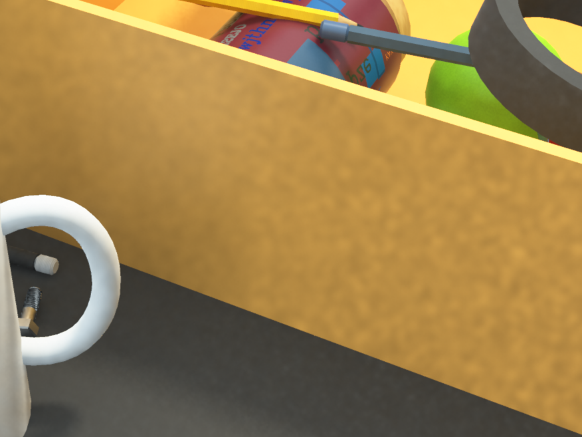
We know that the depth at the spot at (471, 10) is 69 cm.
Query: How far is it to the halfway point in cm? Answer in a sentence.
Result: It works out to 34.5 centimetres.
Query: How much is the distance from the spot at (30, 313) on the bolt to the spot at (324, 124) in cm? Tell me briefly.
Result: 14.6 centimetres
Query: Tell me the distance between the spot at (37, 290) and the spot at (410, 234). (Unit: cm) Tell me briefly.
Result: Straight line: 15.6 centimetres.
